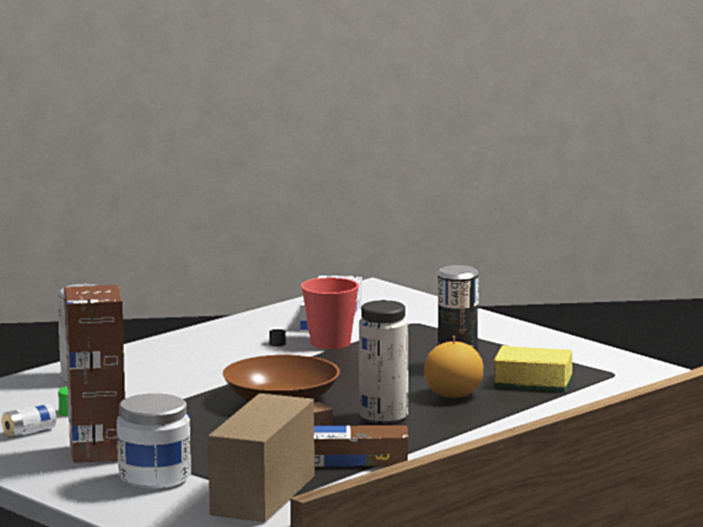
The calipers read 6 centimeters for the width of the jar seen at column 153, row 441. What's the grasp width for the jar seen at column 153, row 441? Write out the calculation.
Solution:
Actual span = 6.0 cm, as given
There's nothing to calculate: the width is 6.0 cm.
